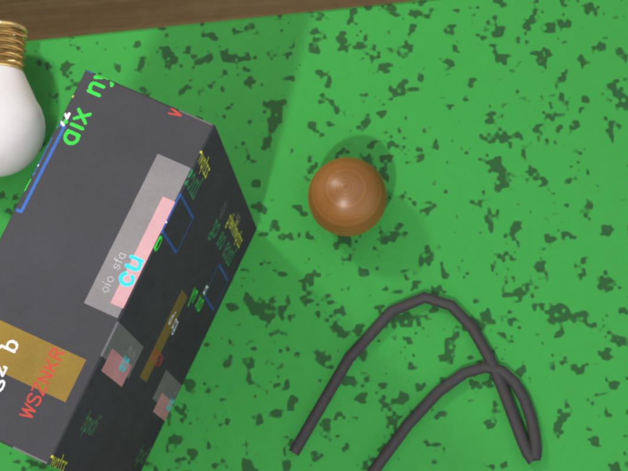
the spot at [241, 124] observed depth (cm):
92.5
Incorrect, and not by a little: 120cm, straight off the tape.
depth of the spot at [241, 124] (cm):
120
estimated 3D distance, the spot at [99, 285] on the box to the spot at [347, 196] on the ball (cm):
26
